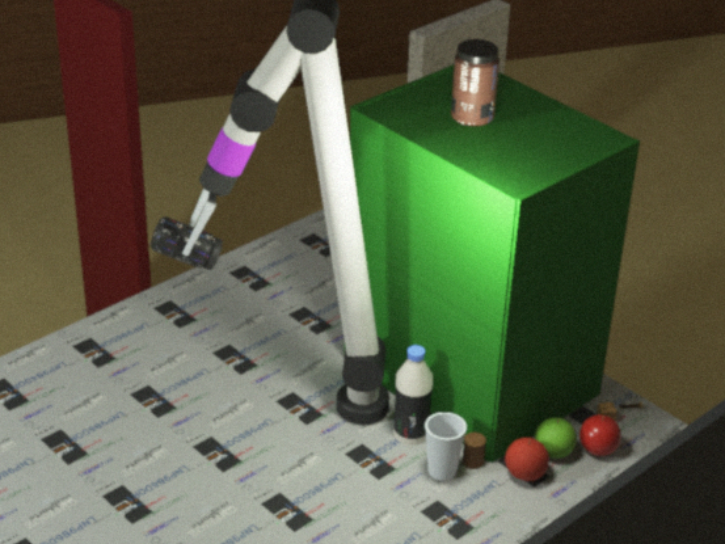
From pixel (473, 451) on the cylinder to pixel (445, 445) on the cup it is 0.08 meters.
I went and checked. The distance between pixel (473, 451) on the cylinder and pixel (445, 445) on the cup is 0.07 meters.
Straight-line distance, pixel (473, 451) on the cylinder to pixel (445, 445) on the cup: 0.07 meters.
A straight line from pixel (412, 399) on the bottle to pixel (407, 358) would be 0.1 meters long.
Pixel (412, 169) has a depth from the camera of 2.03 meters.
